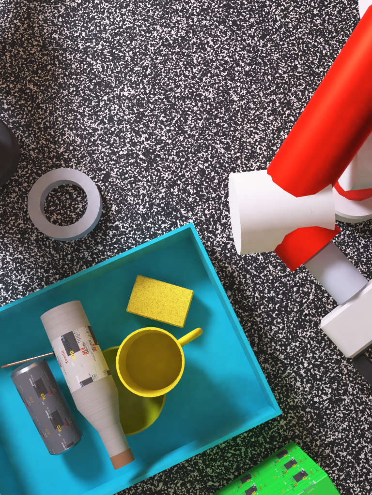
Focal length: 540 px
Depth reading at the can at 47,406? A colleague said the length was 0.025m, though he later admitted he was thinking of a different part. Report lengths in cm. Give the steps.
Actual size ~ 13.7 cm
Edges: (25, 363), (69, 449)
Size in pixels = sqrt((69 - 25)**2 + (449 - 363)**2) = 97 px
Distance = focal length * actual size / size in pixels = 540 * 13.7 / 97 = 76.3 cm
